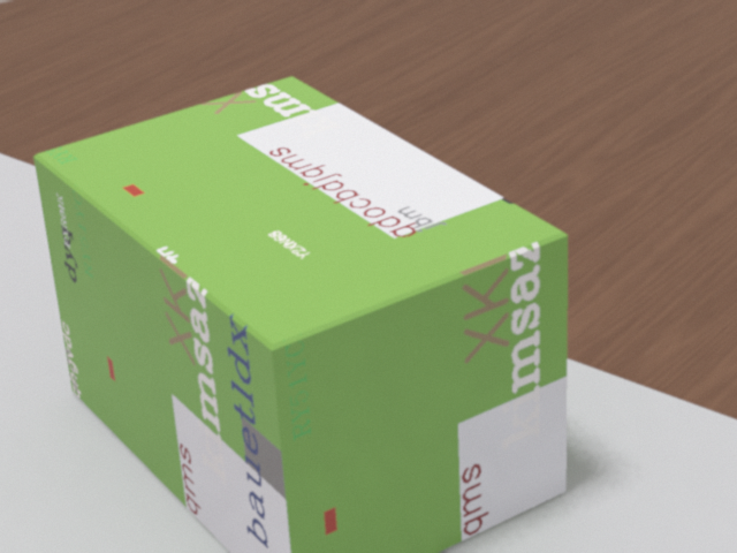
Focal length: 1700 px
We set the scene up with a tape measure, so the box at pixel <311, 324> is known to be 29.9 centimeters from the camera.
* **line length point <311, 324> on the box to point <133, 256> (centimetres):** 5.3
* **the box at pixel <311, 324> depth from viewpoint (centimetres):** 29.9
